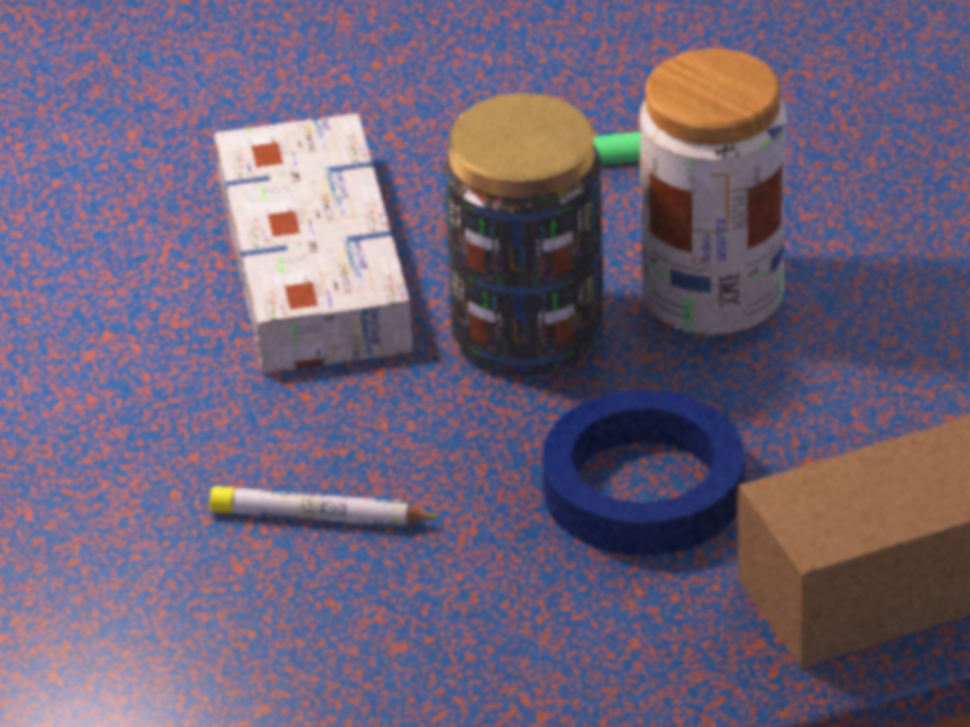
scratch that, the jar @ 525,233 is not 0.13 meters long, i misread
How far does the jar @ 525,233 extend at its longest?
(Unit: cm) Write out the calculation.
Depth ≈ 222.1 cm
Edge pixels: (520, 93), (528, 373)
Apparent size = √((528 - 520)² + (373 - 93)²) = 280 px
Focal length ≈ 4050 px
Physical size = depth × apparent size / focal length = 222.1 × 280 / 4050 = 15.4 cm
